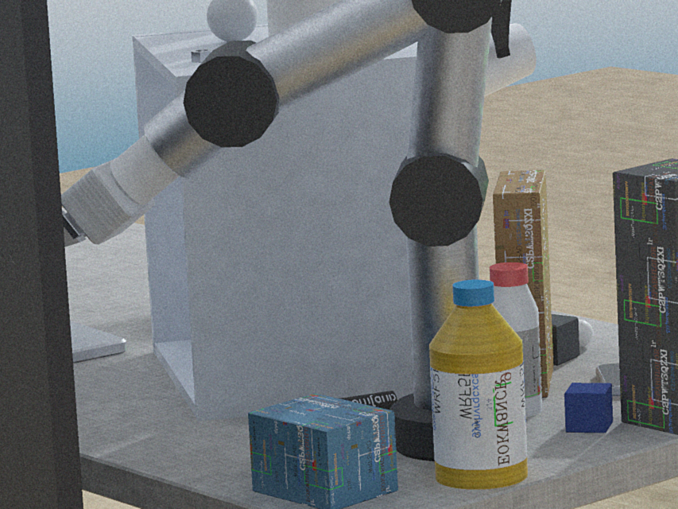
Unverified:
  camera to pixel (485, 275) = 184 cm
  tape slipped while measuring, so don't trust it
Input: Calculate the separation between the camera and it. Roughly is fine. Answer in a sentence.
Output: That's 648 cm.
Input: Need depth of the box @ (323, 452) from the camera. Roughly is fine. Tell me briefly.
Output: 233 cm from the camera.
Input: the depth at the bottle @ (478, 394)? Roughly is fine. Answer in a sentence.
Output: Its depth is about 236 cm.
